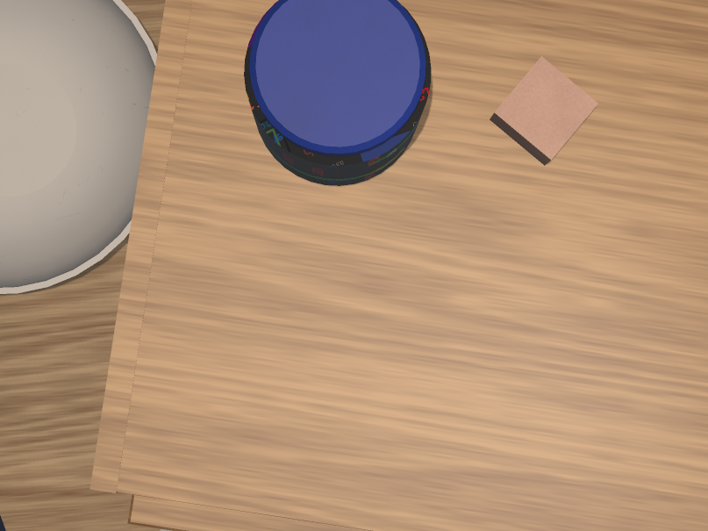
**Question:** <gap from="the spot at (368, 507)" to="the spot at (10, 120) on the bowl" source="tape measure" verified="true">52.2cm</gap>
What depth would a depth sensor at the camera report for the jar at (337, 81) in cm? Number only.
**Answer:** 101.9

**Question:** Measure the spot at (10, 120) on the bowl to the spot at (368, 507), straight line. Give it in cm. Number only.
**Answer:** 52.2

